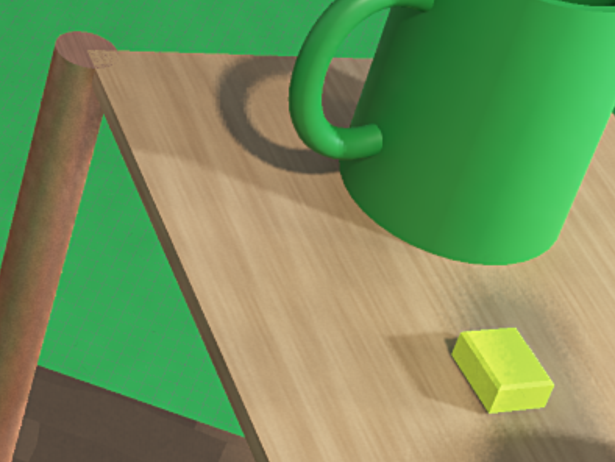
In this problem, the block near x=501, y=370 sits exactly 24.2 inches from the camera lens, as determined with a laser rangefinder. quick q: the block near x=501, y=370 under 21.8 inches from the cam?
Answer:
nope
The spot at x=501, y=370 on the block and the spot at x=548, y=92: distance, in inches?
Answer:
3.3 inches
